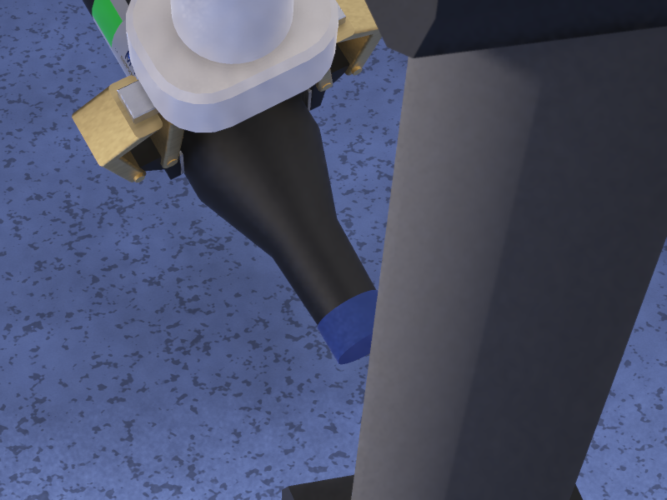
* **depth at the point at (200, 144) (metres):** 0.642
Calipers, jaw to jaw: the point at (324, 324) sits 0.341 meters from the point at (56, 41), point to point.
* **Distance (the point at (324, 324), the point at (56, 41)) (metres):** 0.341
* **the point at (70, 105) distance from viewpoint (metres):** 0.842
